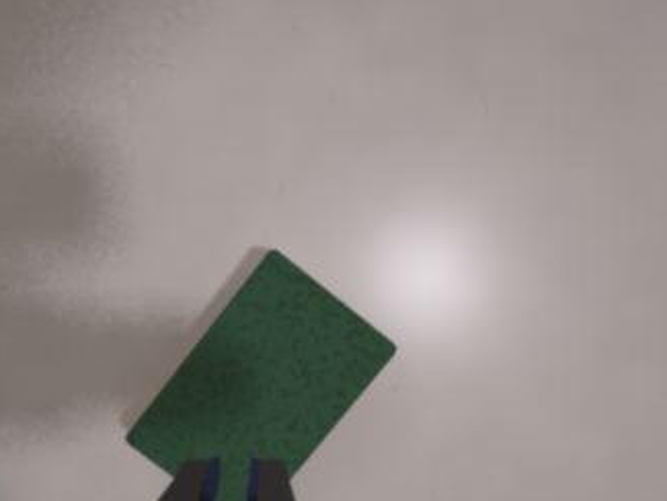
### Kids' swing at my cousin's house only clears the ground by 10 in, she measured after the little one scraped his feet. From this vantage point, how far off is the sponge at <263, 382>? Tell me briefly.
The depth of the sponge at <263, 382> is 10 in.

